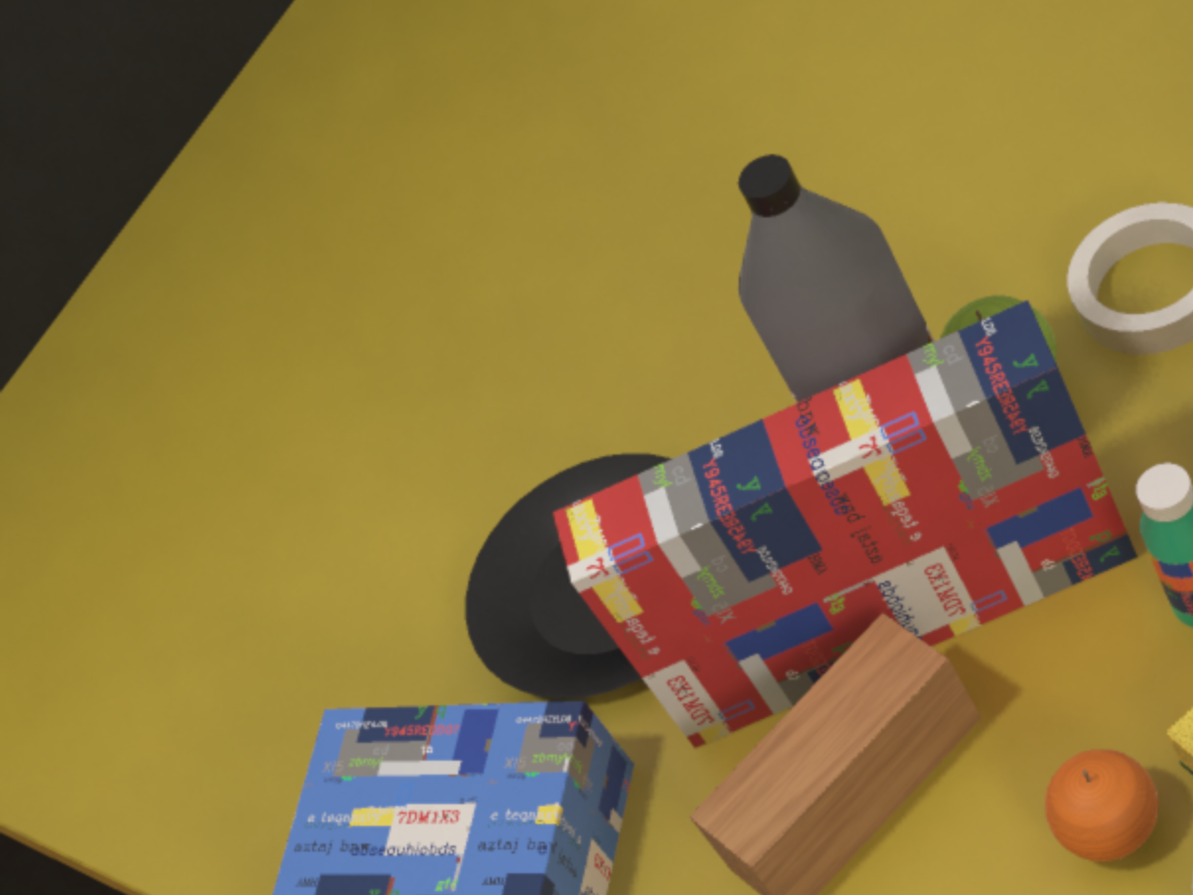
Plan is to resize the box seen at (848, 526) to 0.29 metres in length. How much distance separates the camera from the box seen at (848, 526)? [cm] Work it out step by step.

True span ≈ 29.1 cm
Edge pixels: (613, 637), (1082, 428)
Apparent span = √((1082 - 613)² + (637 - 428)²) = 513 px
Focal length ≈ 2640 px
Depth = focal length × true span / apparent span = 2640 × 29.1 / 513 = 149.8 cm
